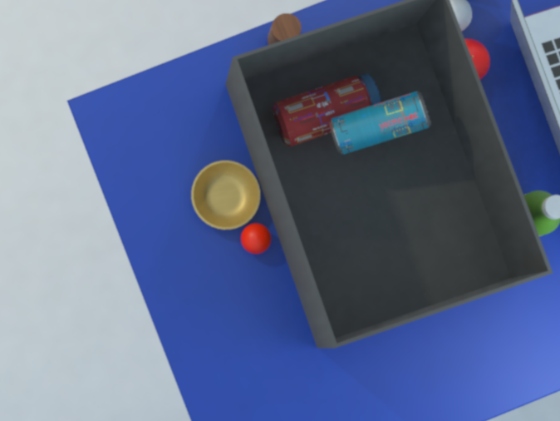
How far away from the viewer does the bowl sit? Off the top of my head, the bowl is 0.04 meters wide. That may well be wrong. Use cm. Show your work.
Real size ≈ 9.8 cm
Edges: (191, 195), (259, 195)
Size in pixels = 259 - 191 = 68 px
Focal length ≈ 1580 px
Distance = focal length × real size / size in pixels = 1580 × 9.8 / 68 = 227.7 cm
